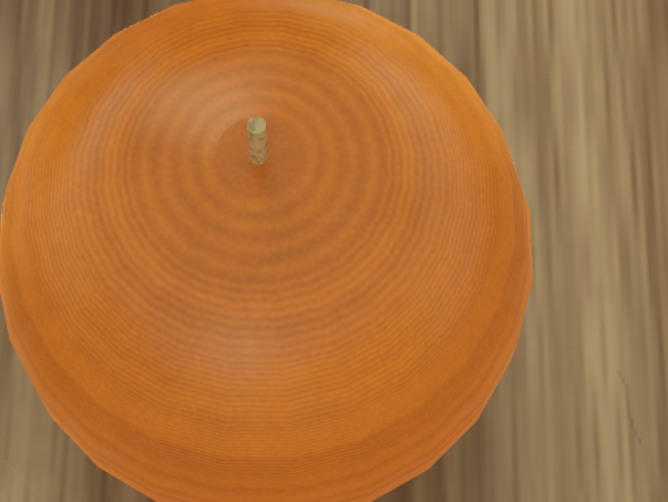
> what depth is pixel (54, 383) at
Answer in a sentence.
Its depth is about 24.1 cm.
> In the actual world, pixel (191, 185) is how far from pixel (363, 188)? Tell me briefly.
roughly 2.4 cm
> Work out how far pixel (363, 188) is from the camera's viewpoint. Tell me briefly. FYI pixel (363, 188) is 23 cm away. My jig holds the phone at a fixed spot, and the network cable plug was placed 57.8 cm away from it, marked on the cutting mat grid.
23 cm, as you mentioned.
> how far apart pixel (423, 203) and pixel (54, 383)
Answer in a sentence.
I get 6.1 cm.
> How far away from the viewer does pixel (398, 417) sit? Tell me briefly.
23.7 cm from the camera.
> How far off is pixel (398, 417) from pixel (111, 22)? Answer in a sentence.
I get 12.3 cm.
